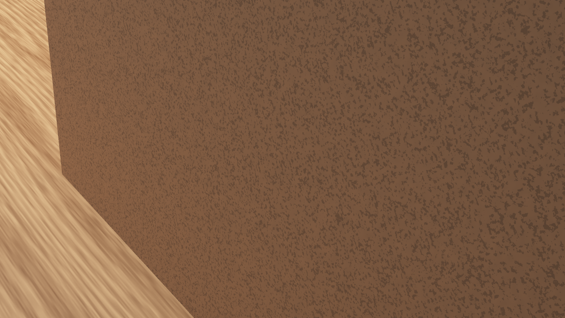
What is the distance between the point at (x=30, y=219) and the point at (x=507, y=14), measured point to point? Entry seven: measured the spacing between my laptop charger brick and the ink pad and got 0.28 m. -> 0.23 m
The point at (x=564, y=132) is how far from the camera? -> 0.12 m
